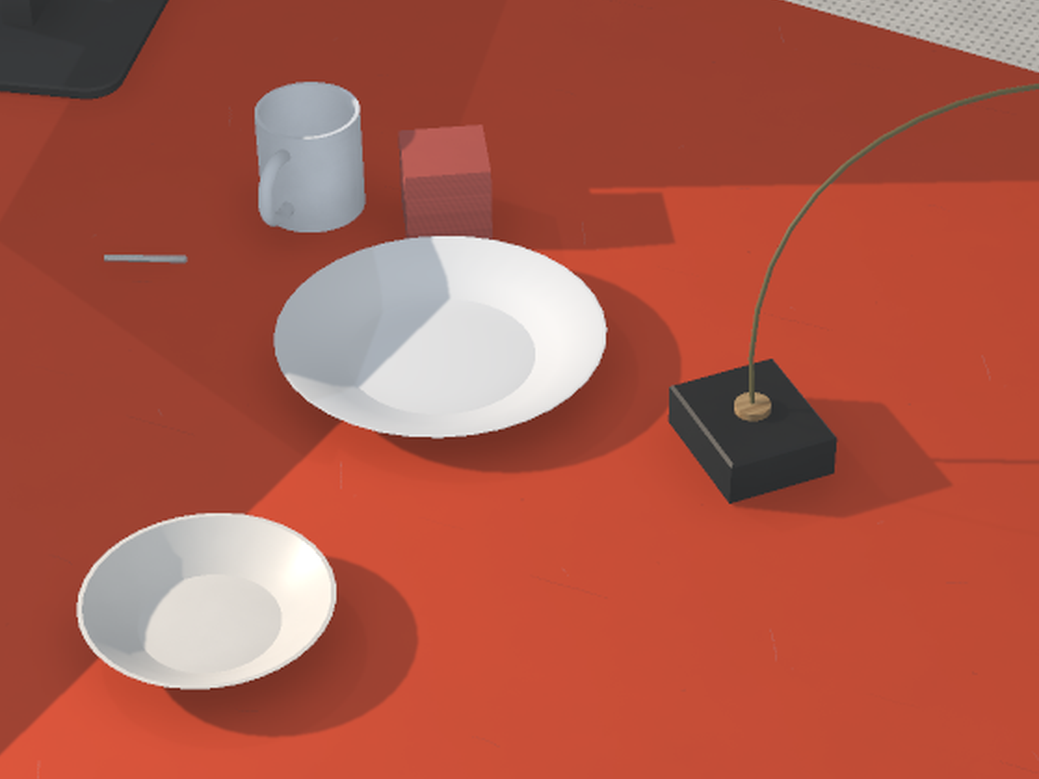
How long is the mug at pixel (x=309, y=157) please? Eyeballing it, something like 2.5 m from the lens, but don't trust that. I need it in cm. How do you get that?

Depth ≈ 193.9 cm
Endpoints: (306, 82), (313, 231)
Apparent span = √((313 − 306)² + (231 − 82)²) = 149 px
Focal length ≈ 2700 px
Physical span = depth × apparent span / focal length = 193.9 × 149 / 2700 = 10.7 cm
